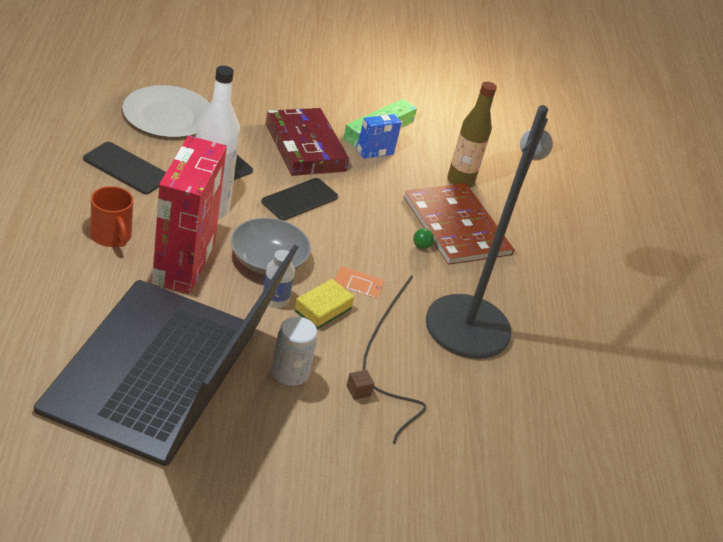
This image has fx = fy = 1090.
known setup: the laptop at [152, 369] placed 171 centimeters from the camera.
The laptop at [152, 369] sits 171 centimeters from the camera.
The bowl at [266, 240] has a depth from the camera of 200 centimeters.
